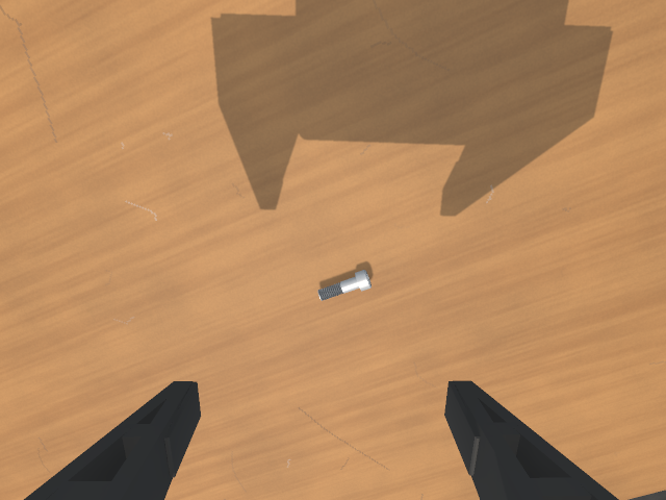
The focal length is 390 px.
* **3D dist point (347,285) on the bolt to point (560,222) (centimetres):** 8.5
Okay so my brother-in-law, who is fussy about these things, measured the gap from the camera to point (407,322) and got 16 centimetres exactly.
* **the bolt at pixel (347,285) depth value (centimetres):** 14.8
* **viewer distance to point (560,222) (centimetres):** 14.4
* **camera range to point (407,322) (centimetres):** 16
